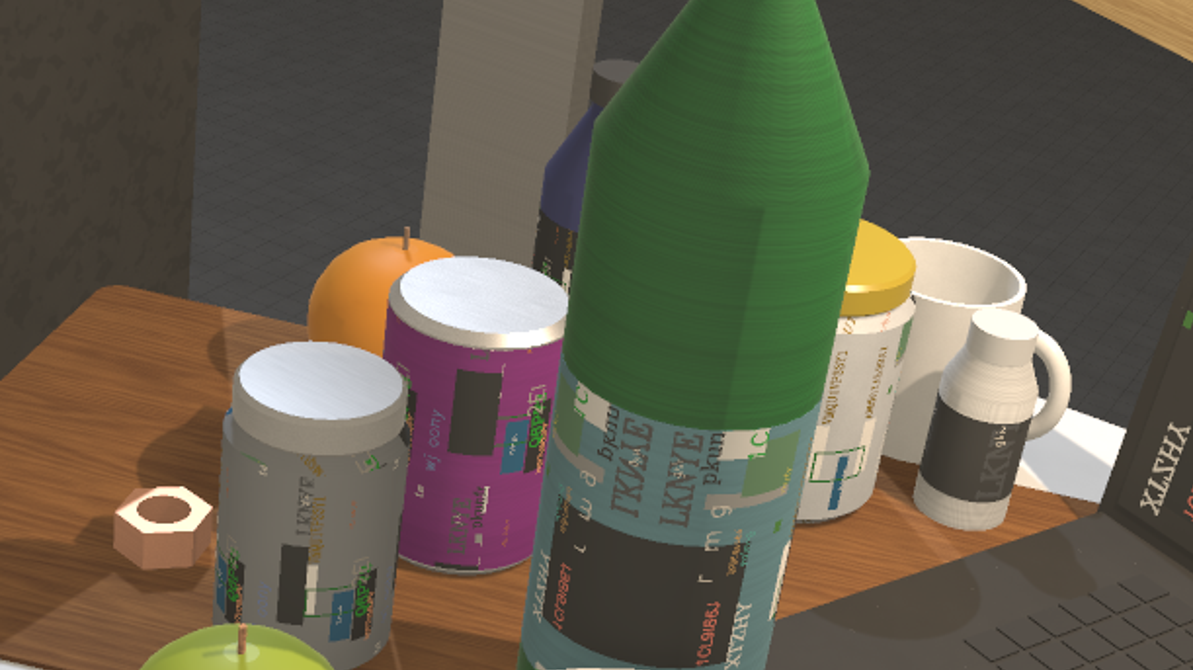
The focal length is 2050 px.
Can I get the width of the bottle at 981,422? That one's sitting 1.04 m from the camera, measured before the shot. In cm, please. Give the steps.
Depth = 104.0 cm (from the question)
Edges: (933, 406), (1028, 431)
Apparent size = sqrt((1028 - 933)^2 + (431 - 406)^2) = 98 px
True size = depth * apparent size / focal length = 104.0 * 98 / 2050 = 5.0 cm
